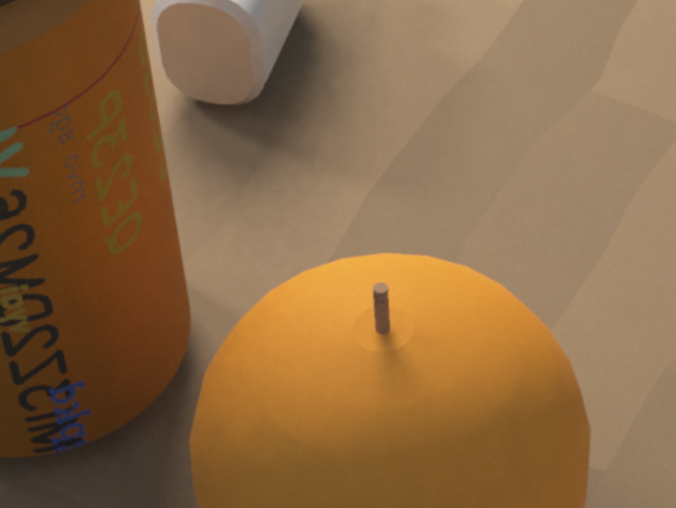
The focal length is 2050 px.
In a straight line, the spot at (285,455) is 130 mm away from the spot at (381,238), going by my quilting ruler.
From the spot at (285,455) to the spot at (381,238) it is 130 mm.
